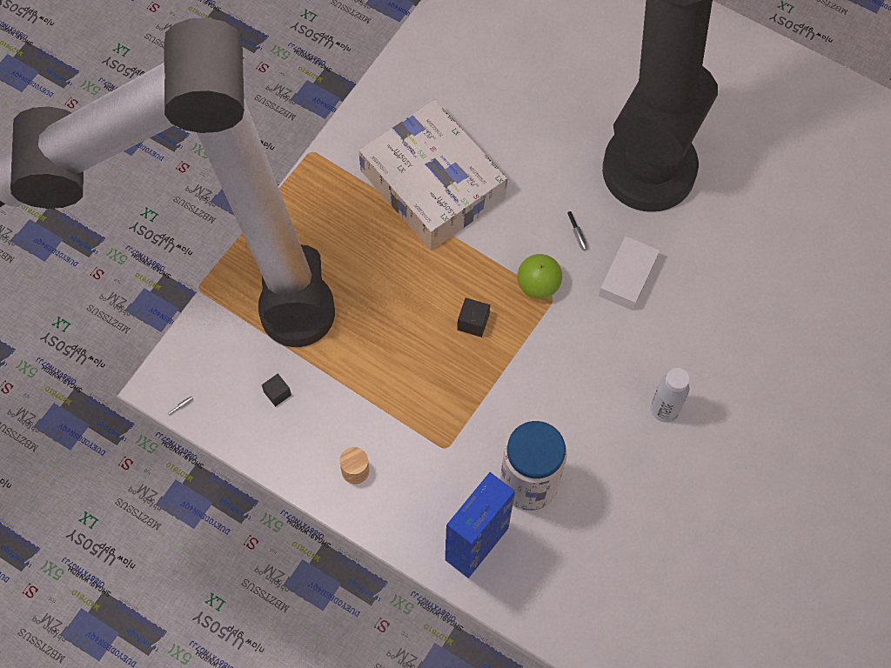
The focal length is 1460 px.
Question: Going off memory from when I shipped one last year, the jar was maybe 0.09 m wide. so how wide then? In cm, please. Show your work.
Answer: Distance from the camera ≈ 188.0 cm
Opposite edges: (503, 459), (562, 471)
Span in the image = sqrt((562 - 503)^2 + (471 - 459)^2) = 60 px
Physical span = distance from the camera * span in the image / focal length = 188.0 * 60 / 1460 = 7.7 cm
